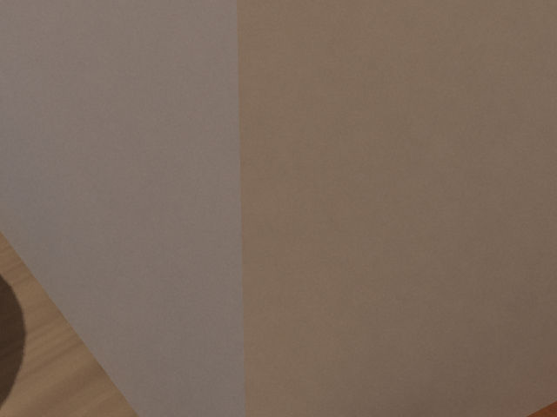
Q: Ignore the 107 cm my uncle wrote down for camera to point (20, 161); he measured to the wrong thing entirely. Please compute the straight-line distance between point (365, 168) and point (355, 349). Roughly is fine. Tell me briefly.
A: Close to 4 cm.
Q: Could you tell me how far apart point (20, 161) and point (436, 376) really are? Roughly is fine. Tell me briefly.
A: Roughly 14 cm.
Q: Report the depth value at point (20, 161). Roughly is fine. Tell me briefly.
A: Depth: 29 cm.
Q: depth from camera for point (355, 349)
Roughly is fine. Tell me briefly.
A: Estimated at 21 cm.
